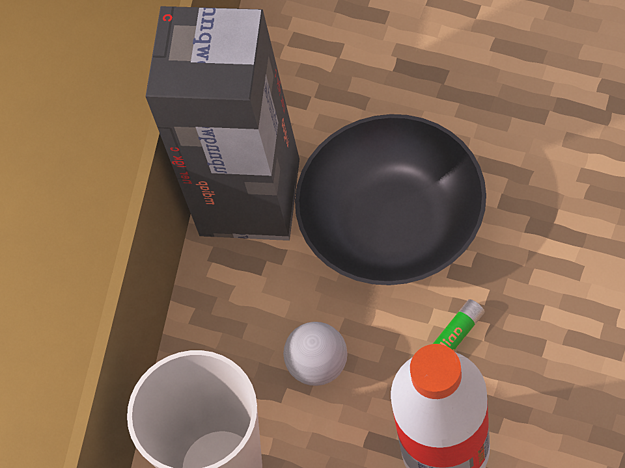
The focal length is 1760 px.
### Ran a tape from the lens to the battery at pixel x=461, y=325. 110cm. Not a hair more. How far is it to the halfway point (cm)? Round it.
55

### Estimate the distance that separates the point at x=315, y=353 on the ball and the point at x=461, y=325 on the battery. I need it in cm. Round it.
10

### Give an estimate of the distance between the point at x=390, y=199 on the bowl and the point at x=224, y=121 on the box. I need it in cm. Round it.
18

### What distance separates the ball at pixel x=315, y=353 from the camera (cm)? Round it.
108

